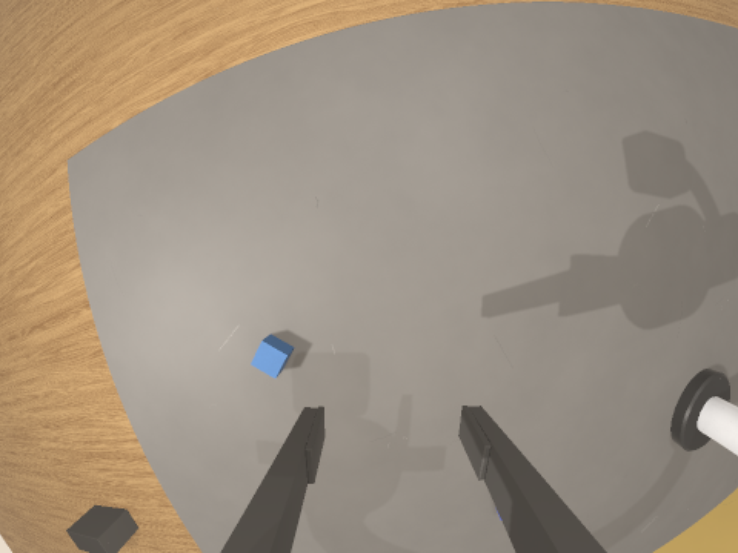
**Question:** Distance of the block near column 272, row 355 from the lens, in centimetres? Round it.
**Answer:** It's roughly 23 cm from the lens.

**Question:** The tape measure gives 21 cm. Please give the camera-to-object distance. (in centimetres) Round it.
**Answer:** It's 21 cm.

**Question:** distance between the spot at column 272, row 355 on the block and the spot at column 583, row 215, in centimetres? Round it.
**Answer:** It comes to 23 cm.

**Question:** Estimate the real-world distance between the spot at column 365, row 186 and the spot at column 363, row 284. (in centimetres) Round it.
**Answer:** 6 cm

